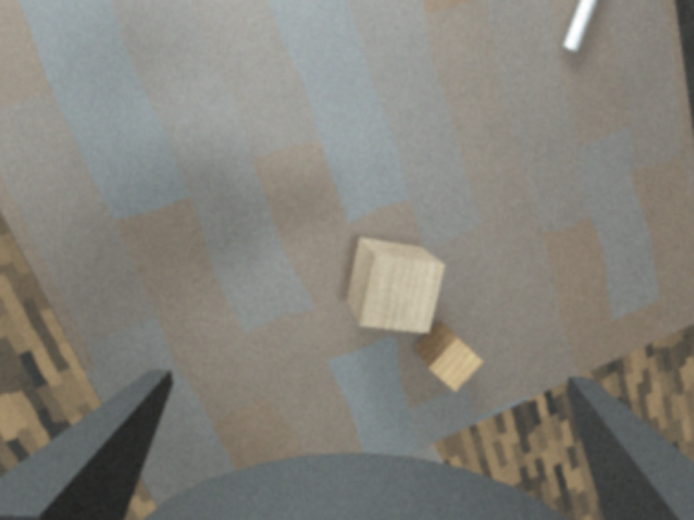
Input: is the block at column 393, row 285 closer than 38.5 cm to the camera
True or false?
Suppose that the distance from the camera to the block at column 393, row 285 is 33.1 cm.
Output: True.
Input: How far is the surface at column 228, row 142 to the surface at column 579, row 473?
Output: Approx. 178.8 cm.
